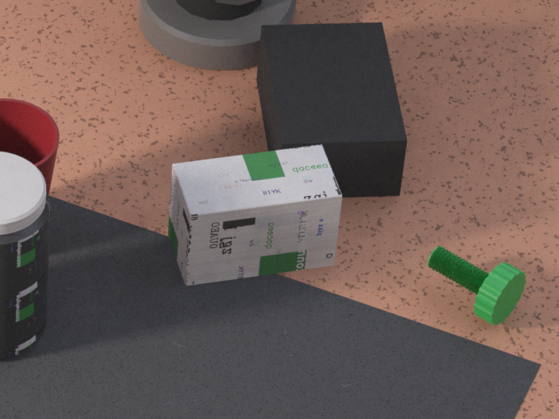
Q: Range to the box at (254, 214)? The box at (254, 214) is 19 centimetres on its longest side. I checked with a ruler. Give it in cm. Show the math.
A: Physical size ≈ 19.0 cm (your figure)
Endpoints: (168, 226), (341, 203)
Apparent size = √((341 - 168)² + (226 - 203)²) = 175 px
Focal length ≈ 3190 px
Depth = focal length · physical size / apparent size = 3190 · 19.0 / 175 = 346.3 cm
